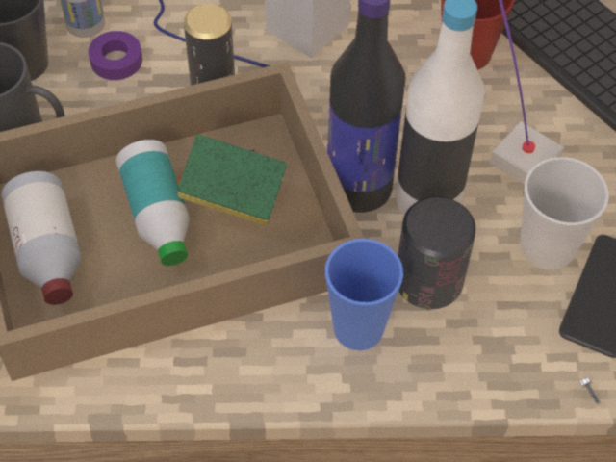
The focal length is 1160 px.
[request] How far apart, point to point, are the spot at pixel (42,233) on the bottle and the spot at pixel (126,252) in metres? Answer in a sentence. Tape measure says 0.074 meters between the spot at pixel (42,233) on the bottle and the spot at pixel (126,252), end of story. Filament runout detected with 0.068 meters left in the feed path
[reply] The segment joining the spot at pixel (42,233) on the bottle and the spot at pixel (126,252) has a length of 0.074 meters.
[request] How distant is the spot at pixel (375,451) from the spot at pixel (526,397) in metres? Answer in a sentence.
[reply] The spot at pixel (526,397) and the spot at pixel (375,451) are 0.648 meters apart.
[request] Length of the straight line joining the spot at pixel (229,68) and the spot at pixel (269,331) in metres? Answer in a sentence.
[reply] A string stretched from the spot at pixel (229,68) to the spot at pixel (269,331) would measure 0.227 meters.
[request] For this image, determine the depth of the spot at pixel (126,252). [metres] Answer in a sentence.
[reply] The z-distance from the camera to the spot at pixel (126,252) is 0.909 meters.
